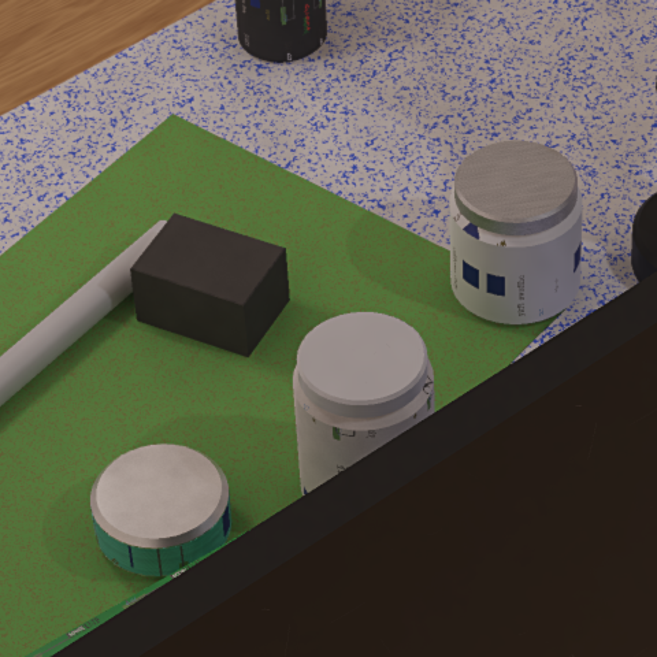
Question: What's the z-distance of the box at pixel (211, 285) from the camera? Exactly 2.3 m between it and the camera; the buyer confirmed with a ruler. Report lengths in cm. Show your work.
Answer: Depth: about 230.0 cm (as stated)
So the depth is 230.0 cm.
